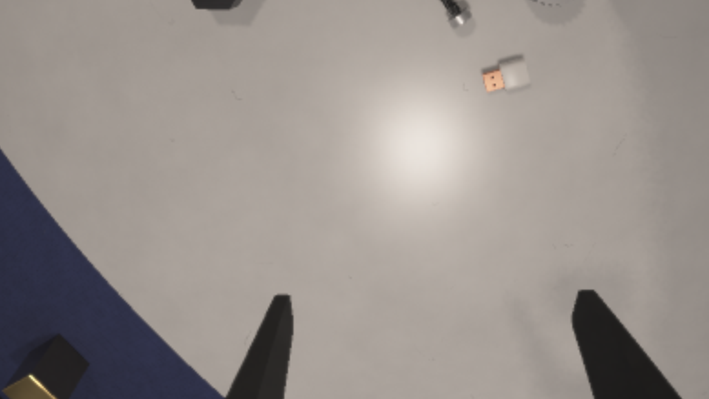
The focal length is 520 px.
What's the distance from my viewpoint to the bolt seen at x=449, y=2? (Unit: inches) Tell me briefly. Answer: 11.6 inches.
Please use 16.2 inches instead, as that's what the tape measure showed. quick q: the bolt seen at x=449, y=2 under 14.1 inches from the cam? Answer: no
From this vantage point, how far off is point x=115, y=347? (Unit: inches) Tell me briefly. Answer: 92.2 inches from the camera.
